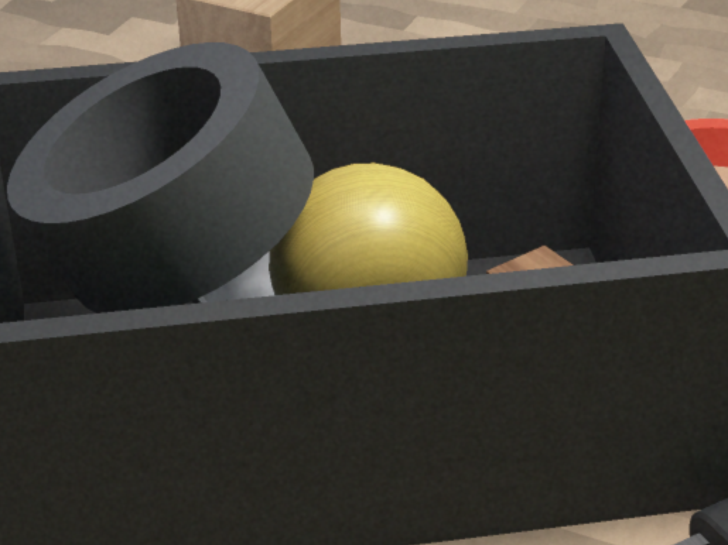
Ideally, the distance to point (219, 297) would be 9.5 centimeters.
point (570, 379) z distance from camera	59.9 centimeters
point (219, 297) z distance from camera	67.8 centimeters
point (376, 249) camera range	60.2 centimeters
